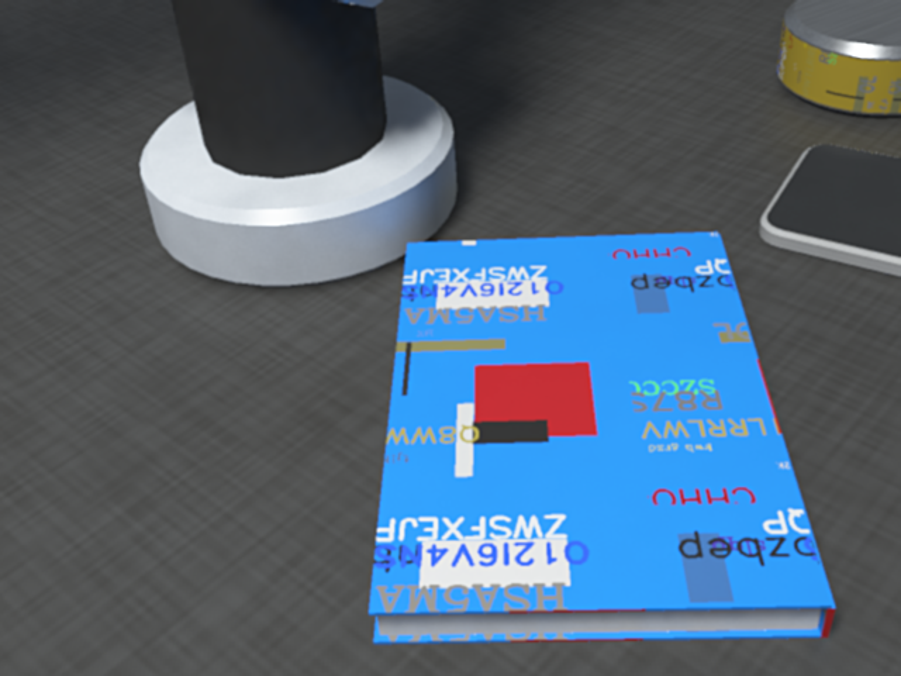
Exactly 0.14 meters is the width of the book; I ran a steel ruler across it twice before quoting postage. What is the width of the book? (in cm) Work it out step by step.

Real span ≈ 14.0 cm (as stated)
So the width is 14.0 cm.
